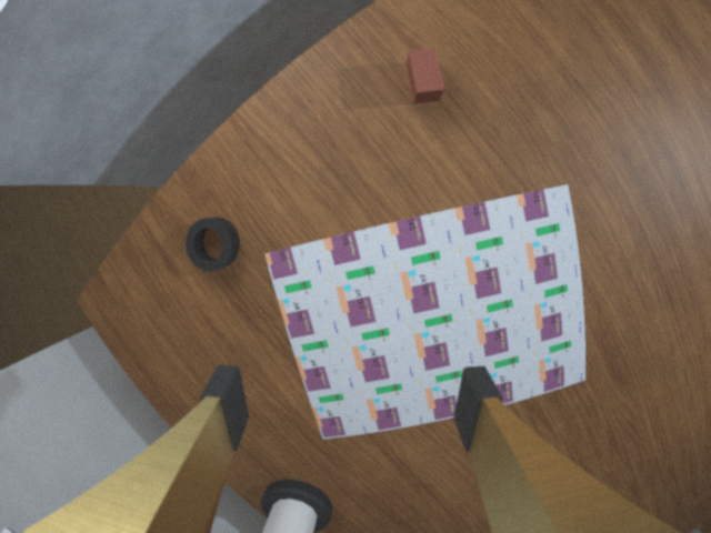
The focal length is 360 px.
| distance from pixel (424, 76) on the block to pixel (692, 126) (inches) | 13.2 |
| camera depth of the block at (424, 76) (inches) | 10.2 |
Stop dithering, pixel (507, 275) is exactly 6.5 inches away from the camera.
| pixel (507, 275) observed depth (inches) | 6.5 |
